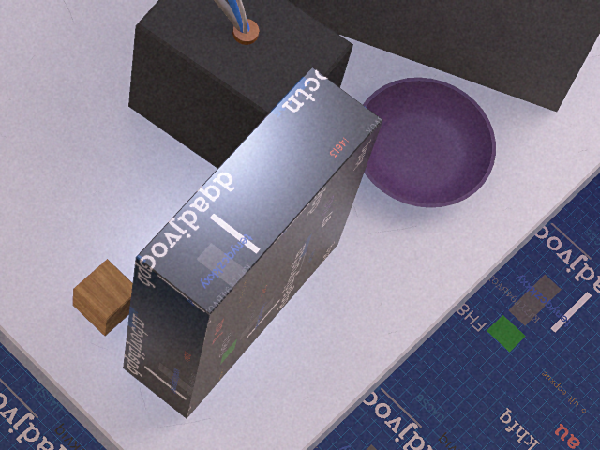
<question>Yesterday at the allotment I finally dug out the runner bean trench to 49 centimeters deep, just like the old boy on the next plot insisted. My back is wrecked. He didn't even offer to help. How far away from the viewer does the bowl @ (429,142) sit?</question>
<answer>The depth at the bowl @ (429,142) is 137.8 centimeters.</answer>
